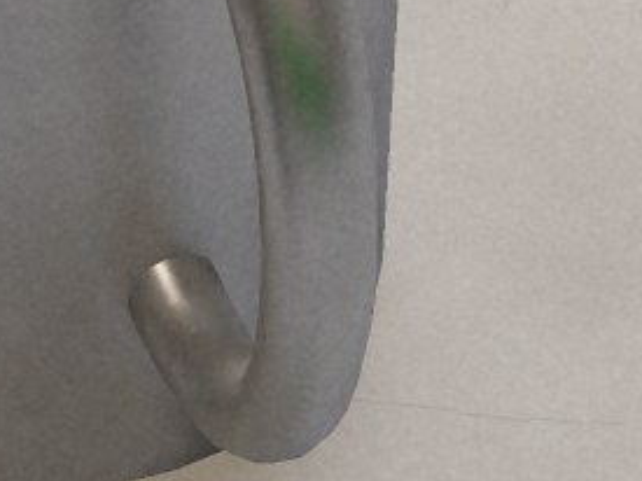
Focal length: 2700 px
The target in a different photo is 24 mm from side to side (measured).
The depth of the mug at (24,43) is 245 mm.
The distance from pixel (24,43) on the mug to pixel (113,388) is 48 mm.
